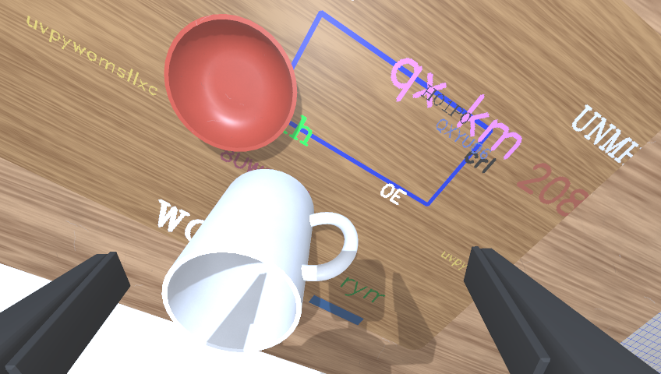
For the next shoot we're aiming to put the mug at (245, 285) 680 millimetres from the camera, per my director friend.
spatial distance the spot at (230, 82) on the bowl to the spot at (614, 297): 419 millimetres
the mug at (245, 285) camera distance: 255 millimetres
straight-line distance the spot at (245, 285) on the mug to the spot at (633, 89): 331 millimetres
